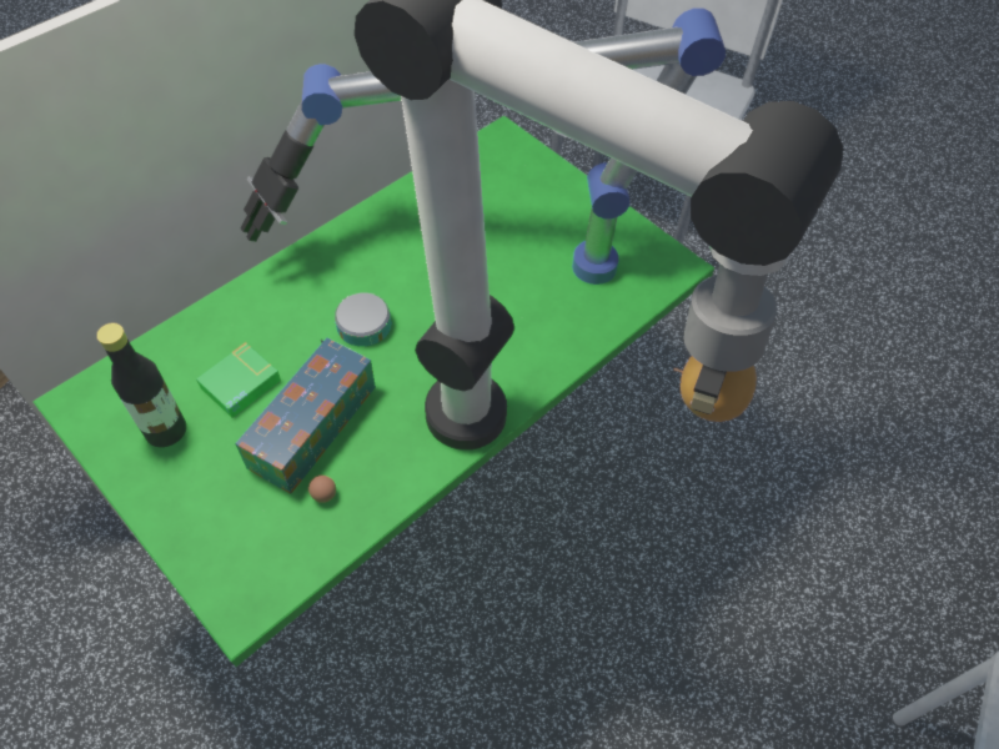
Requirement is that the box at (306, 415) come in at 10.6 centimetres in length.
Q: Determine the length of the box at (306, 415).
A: 21.6 centimetres
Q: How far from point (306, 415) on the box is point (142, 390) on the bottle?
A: 21 centimetres
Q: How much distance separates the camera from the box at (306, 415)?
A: 118.1 centimetres
